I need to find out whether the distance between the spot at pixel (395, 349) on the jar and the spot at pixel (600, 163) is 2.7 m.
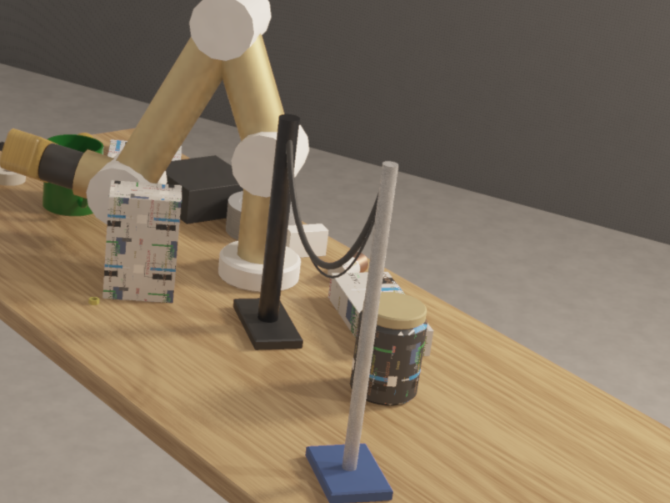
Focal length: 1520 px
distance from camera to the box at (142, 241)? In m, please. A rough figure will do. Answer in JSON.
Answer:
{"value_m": 2.1}
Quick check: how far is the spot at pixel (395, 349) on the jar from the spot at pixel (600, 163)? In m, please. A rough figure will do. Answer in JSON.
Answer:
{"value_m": 3}
